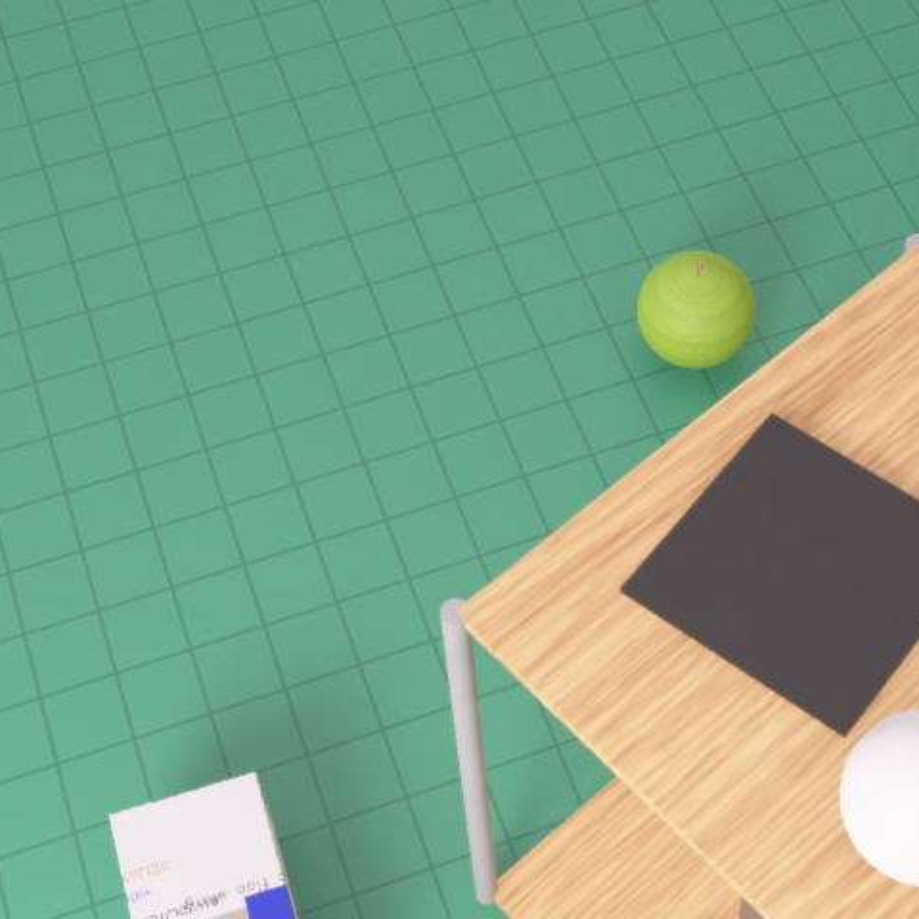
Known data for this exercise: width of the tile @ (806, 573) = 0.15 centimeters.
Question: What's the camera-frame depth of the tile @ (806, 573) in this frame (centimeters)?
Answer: 72.9 centimeters

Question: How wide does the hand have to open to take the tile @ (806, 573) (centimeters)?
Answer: About 9.5 centimeters, going by the photo. Is 0.15 centimeters a typo?

